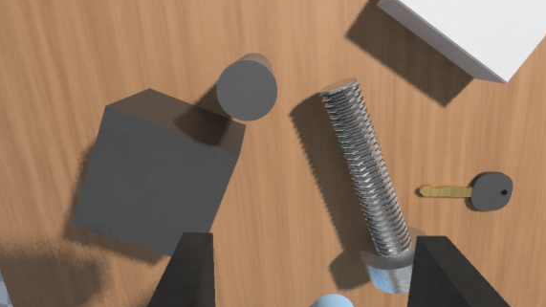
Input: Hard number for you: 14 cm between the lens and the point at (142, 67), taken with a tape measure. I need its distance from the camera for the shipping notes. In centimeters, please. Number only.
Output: 14
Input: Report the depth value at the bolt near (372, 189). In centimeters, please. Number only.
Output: 13.6
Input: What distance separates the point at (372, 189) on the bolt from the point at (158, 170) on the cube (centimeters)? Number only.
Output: 7.9
